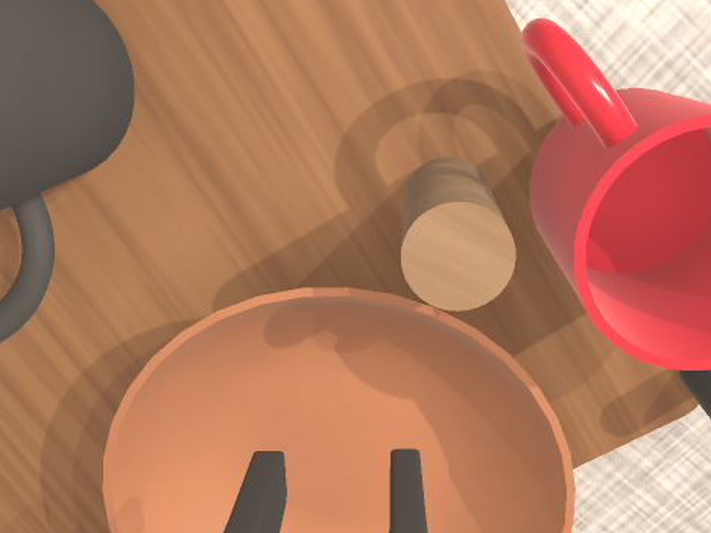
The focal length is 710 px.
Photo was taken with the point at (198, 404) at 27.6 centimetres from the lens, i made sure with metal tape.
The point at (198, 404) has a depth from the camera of 27.6 centimetres.
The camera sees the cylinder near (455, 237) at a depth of 19.2 centimetres.
